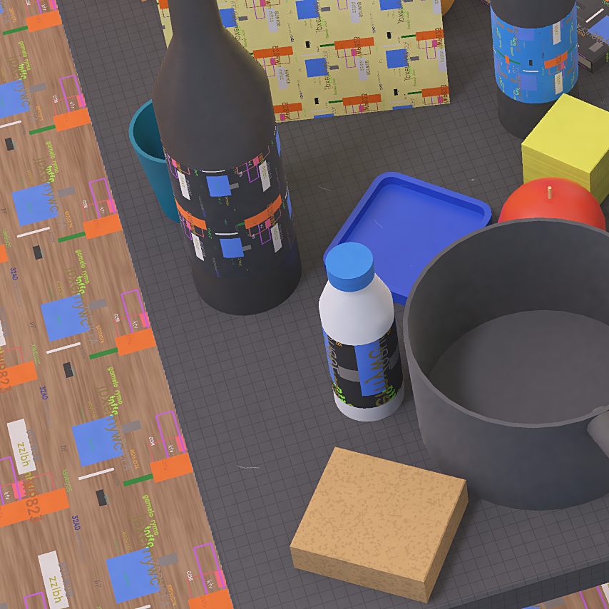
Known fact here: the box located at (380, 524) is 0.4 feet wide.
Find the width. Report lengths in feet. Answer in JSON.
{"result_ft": 0.4}

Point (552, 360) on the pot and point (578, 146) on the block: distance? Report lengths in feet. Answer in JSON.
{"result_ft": 0.7}

